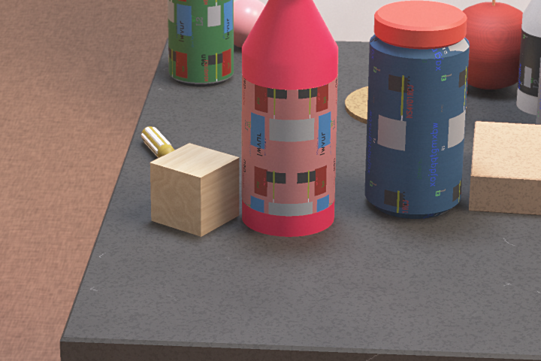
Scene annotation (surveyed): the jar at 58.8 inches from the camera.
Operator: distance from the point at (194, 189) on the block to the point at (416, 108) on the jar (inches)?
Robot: Around 8 inches
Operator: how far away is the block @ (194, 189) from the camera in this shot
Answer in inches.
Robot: Around 58.9 inches
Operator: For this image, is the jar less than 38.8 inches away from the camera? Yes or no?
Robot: No
